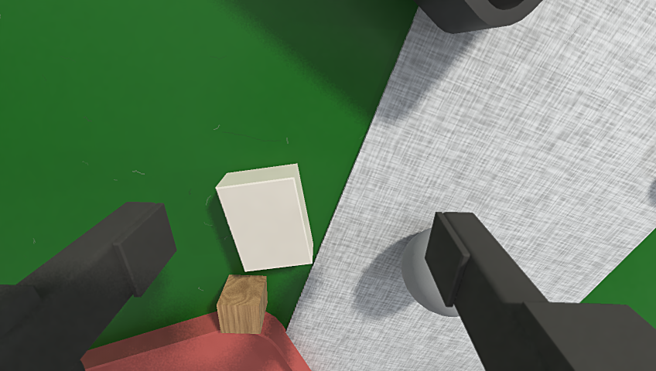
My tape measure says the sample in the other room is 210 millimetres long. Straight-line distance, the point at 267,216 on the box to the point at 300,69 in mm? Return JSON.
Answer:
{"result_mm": 87}
